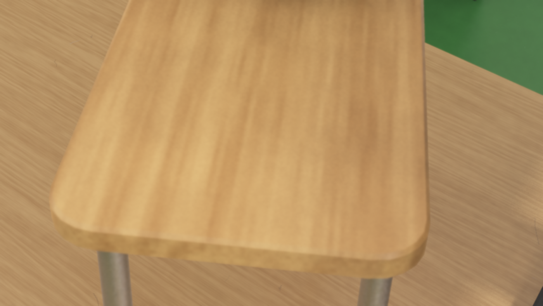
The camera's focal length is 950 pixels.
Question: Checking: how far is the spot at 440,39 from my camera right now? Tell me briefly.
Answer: I'd say 229 centimeters.

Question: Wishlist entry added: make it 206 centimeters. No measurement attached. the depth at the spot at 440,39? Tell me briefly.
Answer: About 229 centimeters.

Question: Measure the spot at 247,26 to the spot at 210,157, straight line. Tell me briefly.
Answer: Approximately 6 centimeters.

